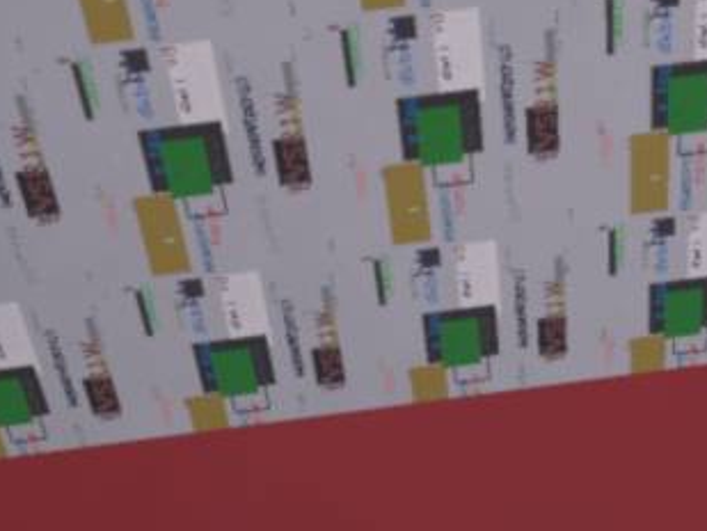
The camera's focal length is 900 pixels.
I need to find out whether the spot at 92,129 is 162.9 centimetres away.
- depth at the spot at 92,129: 19.3 centimetres
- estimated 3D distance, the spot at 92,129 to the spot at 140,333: 5.2 centimetres
